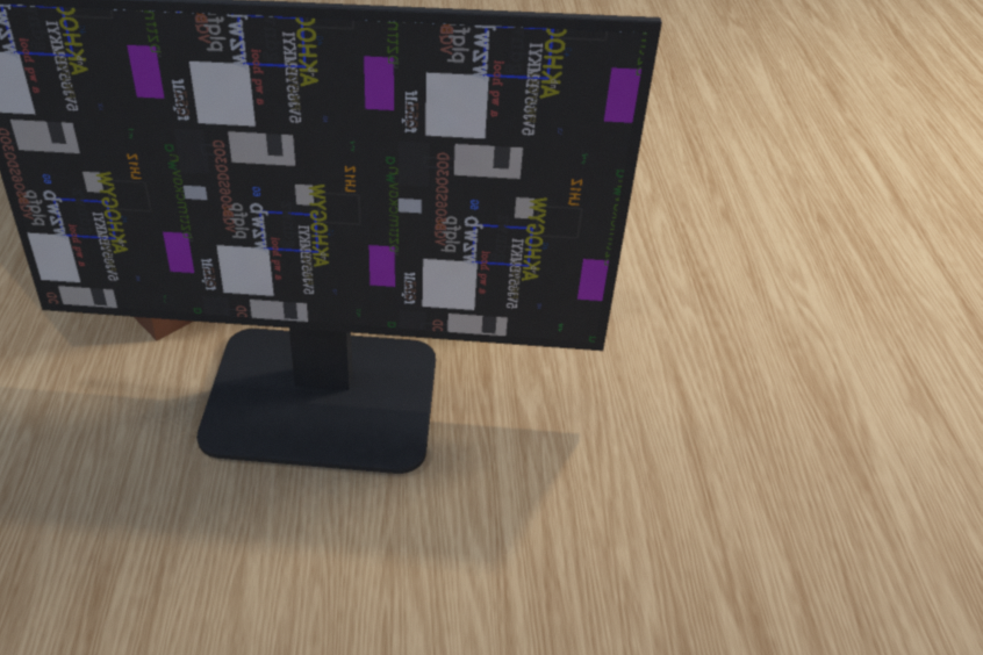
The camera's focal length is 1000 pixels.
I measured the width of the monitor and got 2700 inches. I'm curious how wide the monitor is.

I think there's been a mix-up: it looks like 20.8 inches, not 2700 inches.

